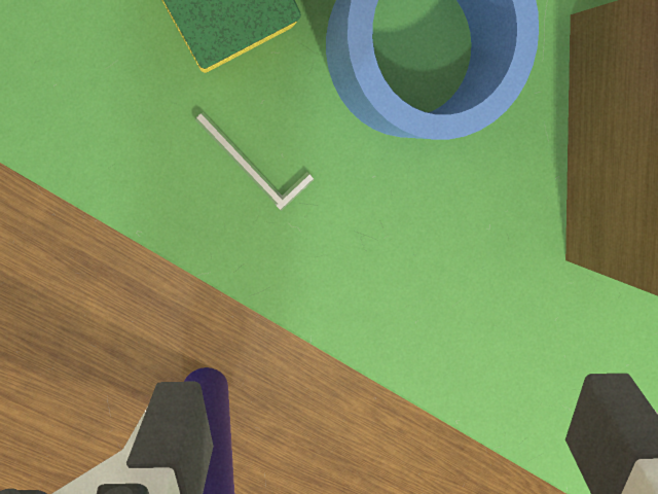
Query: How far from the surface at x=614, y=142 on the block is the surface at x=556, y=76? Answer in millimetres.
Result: 57
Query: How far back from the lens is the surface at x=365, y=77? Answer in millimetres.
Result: 245
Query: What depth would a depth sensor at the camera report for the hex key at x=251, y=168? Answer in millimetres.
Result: 285
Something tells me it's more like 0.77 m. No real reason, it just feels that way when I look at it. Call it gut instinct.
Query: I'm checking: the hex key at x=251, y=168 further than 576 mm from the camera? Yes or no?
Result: No.
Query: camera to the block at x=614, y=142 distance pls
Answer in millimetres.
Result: 292
